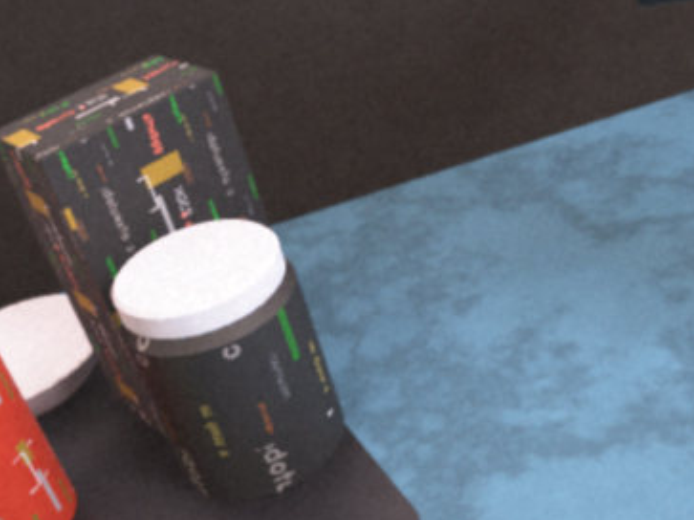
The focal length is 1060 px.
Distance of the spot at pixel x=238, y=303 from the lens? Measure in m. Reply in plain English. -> About 0.458 meters from the camera.
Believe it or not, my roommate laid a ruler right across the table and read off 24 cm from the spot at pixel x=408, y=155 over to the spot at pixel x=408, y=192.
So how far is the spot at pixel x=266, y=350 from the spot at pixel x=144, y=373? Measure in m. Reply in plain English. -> Straight line: 0.058 meters.
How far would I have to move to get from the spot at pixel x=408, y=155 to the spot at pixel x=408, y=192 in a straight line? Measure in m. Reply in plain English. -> It comes to 0.24 meters.
